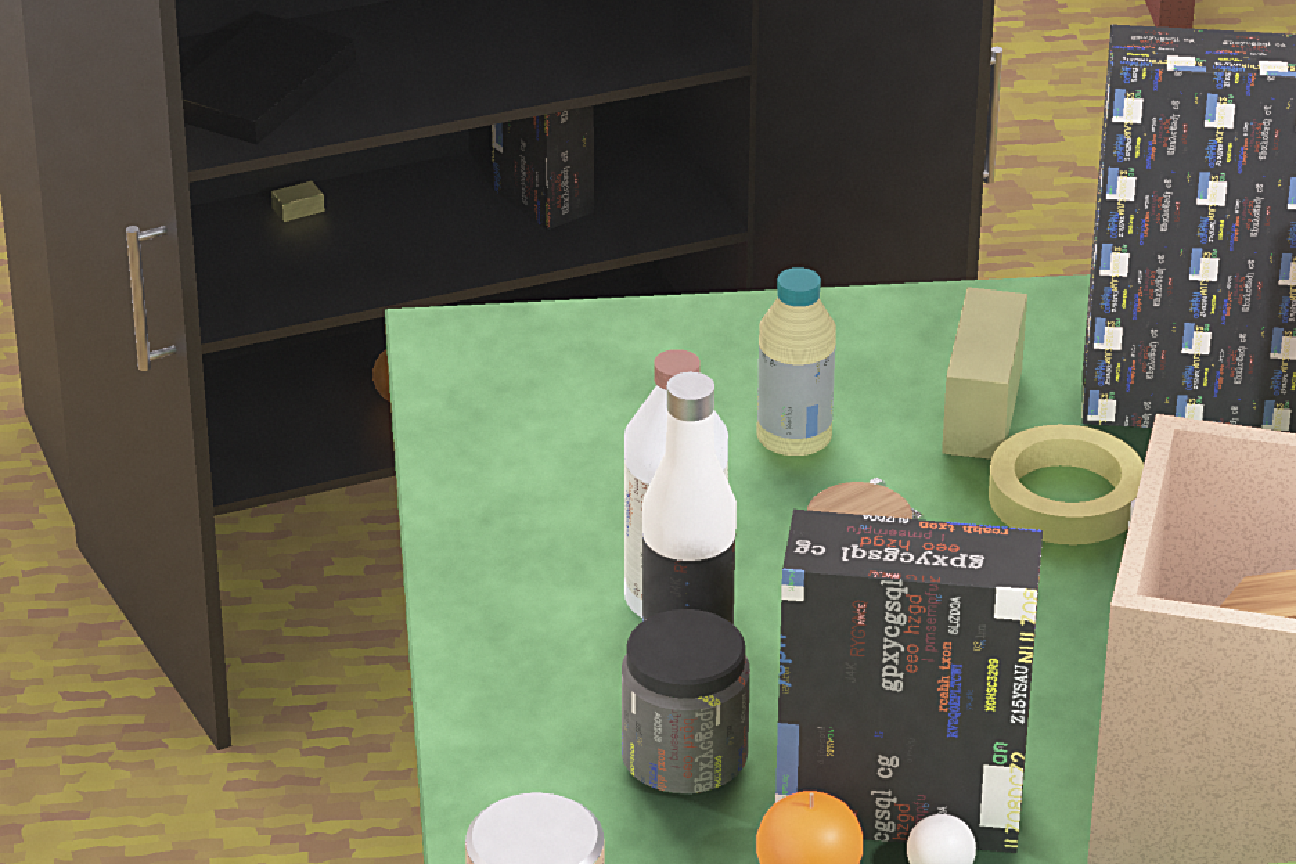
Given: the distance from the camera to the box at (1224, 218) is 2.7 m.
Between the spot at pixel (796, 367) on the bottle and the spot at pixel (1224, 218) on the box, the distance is 0.3 m.
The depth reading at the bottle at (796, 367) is 2.7 m.
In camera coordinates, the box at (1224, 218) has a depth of 2.7 m.
